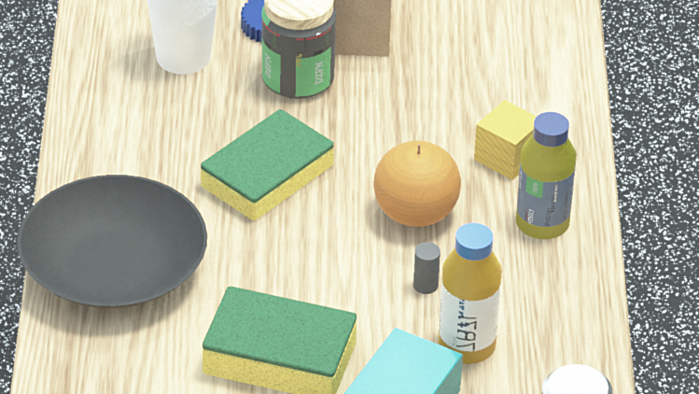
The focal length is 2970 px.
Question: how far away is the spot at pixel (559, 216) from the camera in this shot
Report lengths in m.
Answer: 2.53 metres.

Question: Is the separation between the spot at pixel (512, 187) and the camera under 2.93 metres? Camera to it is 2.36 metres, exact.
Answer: Yes.

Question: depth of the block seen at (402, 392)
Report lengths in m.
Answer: 2.14 metres.

